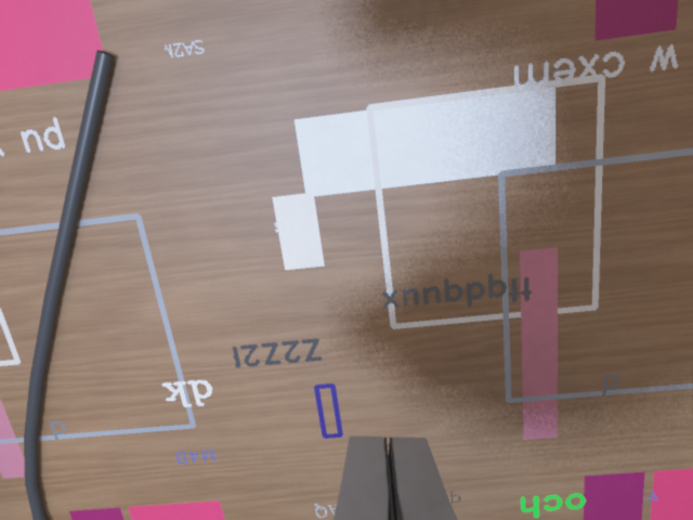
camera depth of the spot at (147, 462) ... 22 cm
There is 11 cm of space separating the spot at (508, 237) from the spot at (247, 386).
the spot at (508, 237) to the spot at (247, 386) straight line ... 11 cm
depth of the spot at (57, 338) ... 20 cm
